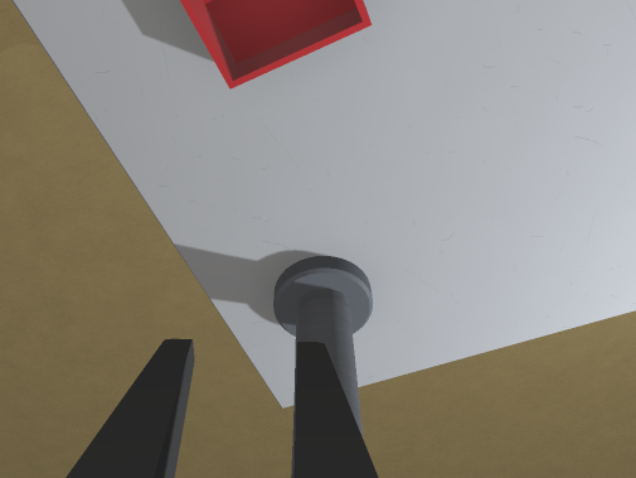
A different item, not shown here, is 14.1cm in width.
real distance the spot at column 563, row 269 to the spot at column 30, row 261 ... 111.7cm
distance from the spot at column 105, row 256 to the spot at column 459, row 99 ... 101.8cm
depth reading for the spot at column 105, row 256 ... 129.1cm
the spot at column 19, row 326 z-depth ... 140.2cm
